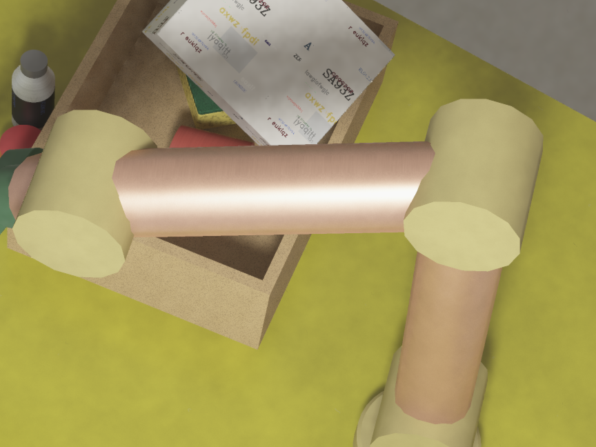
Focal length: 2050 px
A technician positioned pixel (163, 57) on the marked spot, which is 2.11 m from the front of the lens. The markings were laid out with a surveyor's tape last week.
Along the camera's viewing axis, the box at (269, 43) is 1.93 m out.
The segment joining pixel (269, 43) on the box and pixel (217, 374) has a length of 0.31 m.
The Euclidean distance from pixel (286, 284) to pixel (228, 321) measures 0.08 m.
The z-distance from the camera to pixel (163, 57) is 2.11 m.
